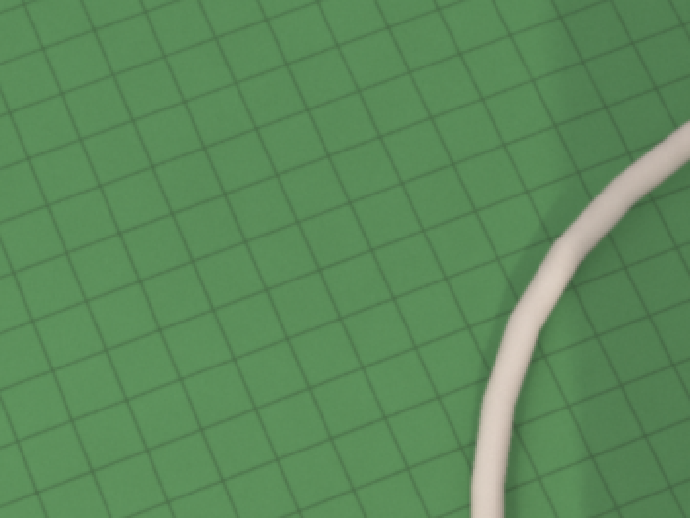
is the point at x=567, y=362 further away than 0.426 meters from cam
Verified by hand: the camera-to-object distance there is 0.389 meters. Nope
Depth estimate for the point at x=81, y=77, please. Roughly 0.407 meters
